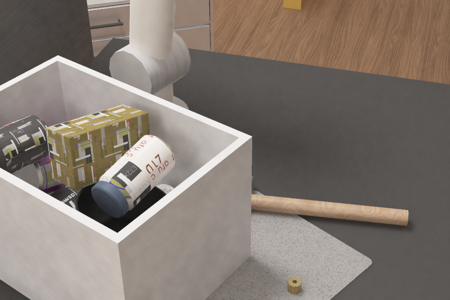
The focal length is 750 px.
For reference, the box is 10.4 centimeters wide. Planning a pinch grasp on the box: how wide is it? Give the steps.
Actual size = 10.4 cm (given)
So the width is 10.4 cm.
